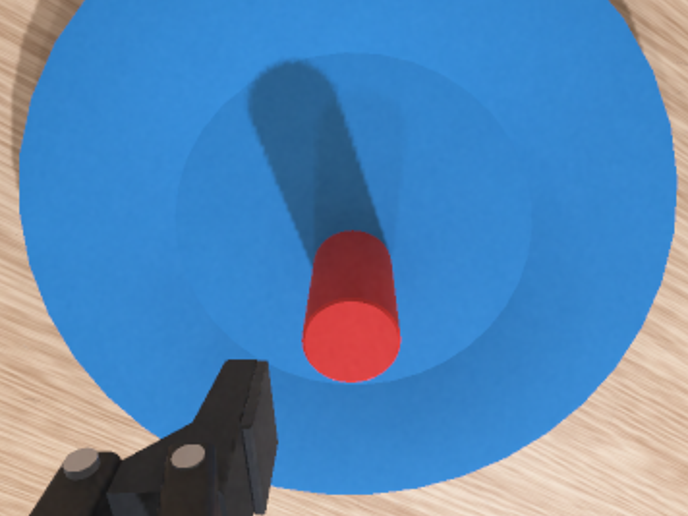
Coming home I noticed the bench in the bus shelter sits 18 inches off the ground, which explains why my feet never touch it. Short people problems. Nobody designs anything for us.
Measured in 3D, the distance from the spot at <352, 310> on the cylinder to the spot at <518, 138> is 3.5 inches.
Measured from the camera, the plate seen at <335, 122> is 8.5 inches away.
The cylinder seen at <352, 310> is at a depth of 7.2 inches.
